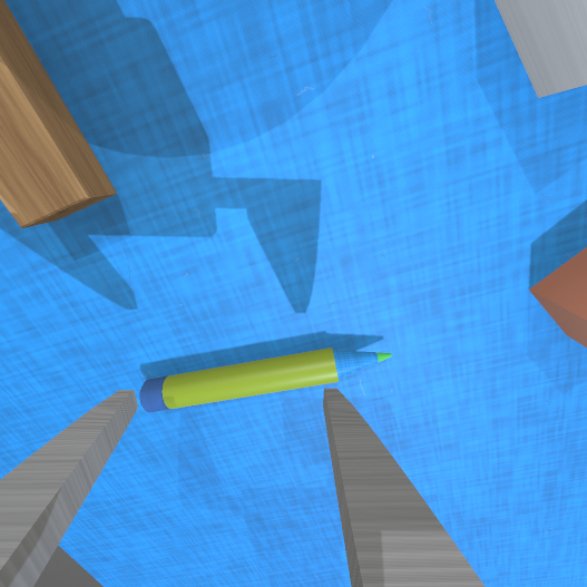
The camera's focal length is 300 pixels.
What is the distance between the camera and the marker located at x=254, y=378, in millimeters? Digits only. 154
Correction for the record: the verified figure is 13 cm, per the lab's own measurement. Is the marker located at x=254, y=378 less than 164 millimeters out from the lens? yes
